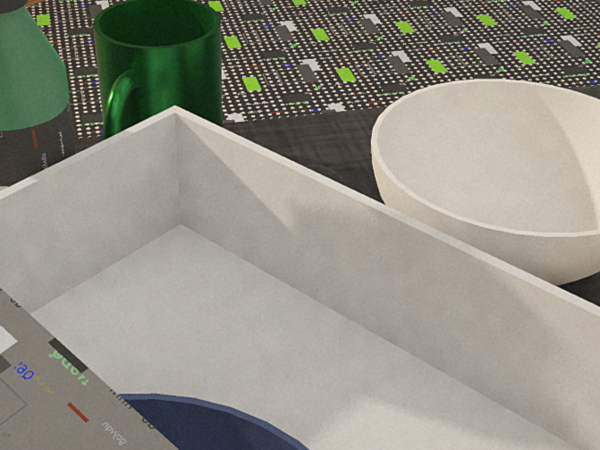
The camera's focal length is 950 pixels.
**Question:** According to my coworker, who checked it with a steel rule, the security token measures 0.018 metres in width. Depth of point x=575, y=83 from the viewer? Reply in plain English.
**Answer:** Along the camera's viewing axis, point x=575, y=83 is 2.769 metres out.

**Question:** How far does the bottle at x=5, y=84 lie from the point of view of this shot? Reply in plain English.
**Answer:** The depth of the bottle at x=5, y=84 is 0.428 metres.

